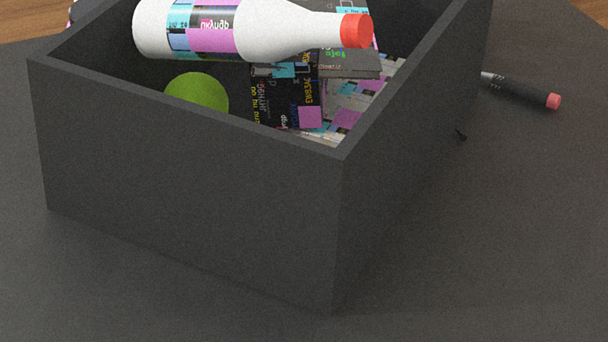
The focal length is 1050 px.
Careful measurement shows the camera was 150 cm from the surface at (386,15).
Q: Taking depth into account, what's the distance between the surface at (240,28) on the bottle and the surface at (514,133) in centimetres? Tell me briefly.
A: Straight line: 46.5 cm.
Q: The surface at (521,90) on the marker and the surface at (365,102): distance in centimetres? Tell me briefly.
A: It comes to 28.7 cm.
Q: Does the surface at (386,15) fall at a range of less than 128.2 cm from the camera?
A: no
